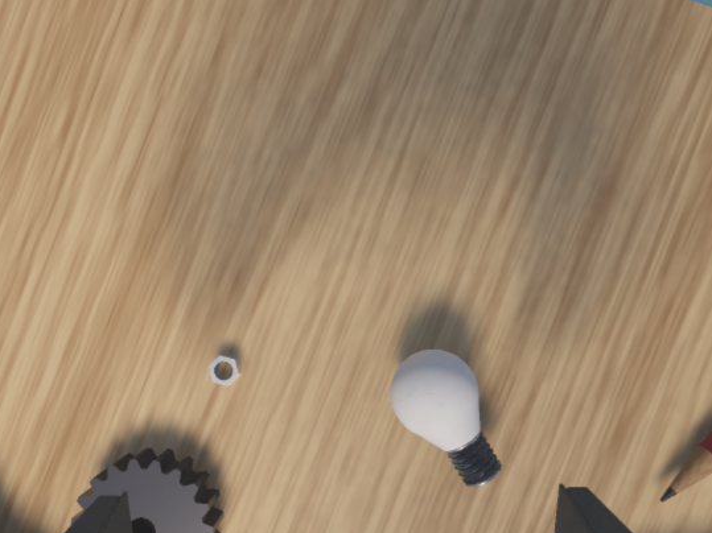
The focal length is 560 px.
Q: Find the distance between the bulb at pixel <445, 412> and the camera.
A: 169 millimeters.
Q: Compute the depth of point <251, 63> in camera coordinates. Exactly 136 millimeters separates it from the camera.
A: 136 millimeters.
